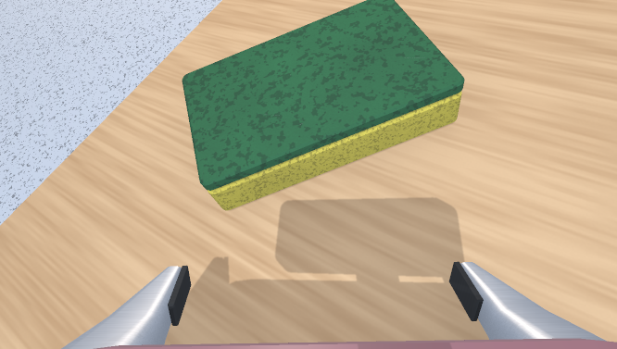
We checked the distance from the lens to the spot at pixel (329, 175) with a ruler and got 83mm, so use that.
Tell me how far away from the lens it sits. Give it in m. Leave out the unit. 0.083
